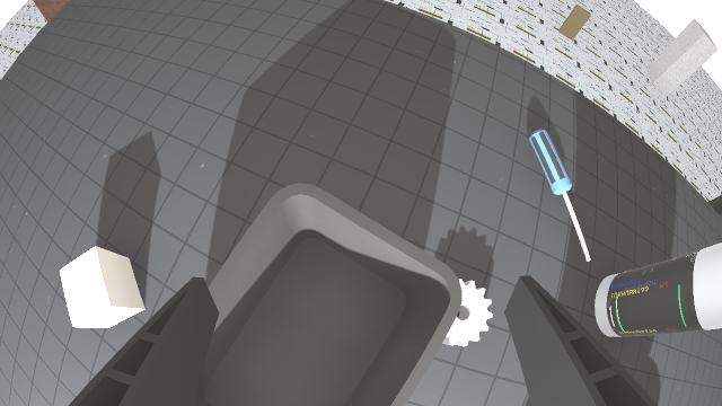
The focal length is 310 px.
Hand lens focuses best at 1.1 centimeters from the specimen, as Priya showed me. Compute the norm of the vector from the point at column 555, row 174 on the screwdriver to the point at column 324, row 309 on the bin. 21.3 centimeters.
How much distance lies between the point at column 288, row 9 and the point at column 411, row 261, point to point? 30.2 centimeters.
